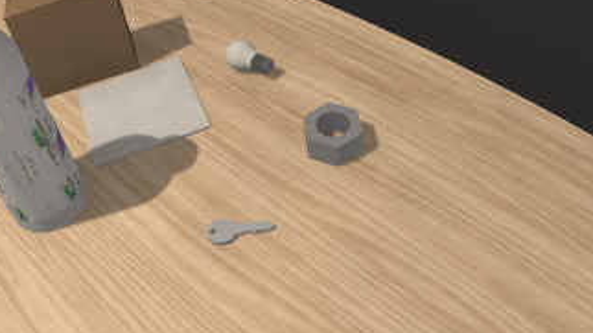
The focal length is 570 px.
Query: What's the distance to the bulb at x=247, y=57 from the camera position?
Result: 17.7 inches.
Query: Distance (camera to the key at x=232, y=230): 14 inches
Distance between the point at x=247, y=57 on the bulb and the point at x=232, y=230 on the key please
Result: 5.9 inches.
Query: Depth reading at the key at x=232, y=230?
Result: 14 inches.
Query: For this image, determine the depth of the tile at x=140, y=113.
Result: 17 inches.
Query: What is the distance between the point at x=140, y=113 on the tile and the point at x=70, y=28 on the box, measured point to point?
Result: 3.5 inches.
